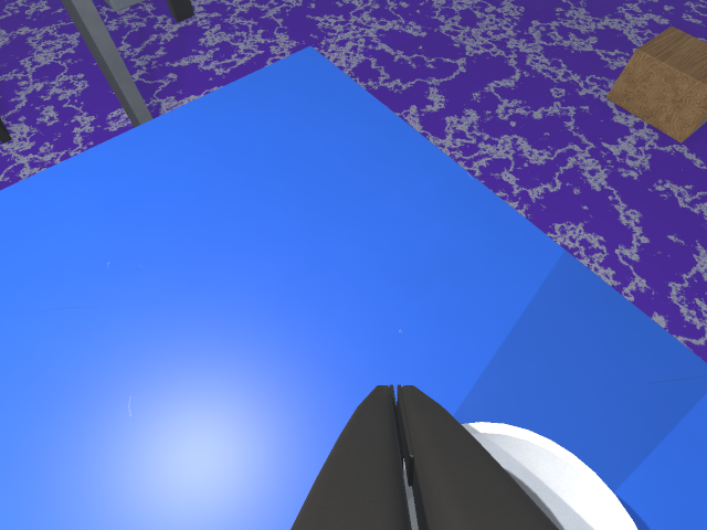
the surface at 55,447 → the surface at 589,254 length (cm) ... 135.9
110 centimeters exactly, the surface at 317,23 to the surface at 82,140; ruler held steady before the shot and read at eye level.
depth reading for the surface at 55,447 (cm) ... 18.9
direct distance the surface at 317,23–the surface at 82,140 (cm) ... 110
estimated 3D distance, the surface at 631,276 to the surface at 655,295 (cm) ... 7.8
